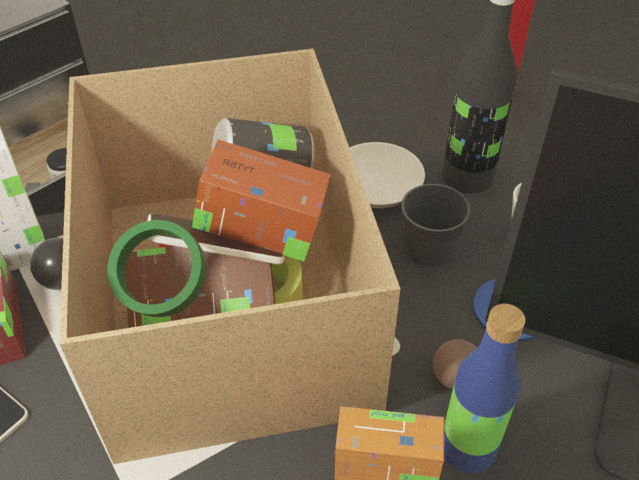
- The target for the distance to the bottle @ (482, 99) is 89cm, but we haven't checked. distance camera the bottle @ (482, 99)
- approx. 95.7cm
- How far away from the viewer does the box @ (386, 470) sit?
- approx. 63.9cm
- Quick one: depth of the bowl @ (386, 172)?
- approx. 110.1cm
